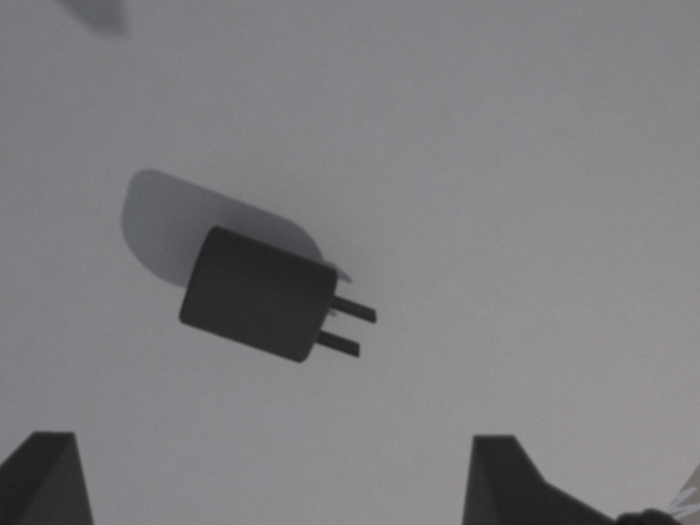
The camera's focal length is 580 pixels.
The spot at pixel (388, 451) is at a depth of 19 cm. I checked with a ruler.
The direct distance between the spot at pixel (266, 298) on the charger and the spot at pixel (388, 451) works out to 8 cm.
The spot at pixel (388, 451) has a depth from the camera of 19 cm.
